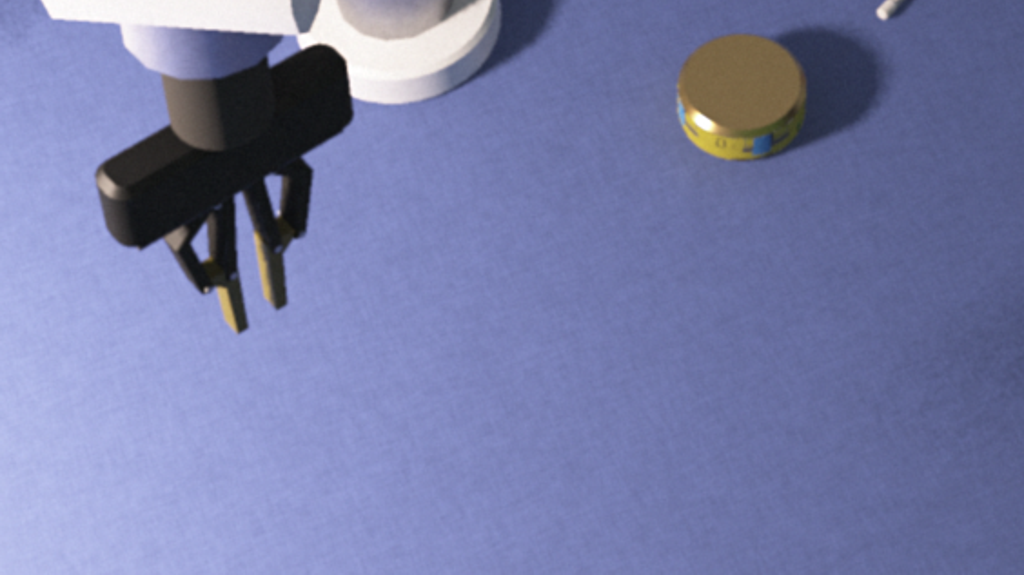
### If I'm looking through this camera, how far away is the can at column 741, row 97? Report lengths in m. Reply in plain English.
Looks like 1.88 m.

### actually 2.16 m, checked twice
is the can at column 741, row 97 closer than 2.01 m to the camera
no

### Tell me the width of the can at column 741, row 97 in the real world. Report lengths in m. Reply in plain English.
0.1 m

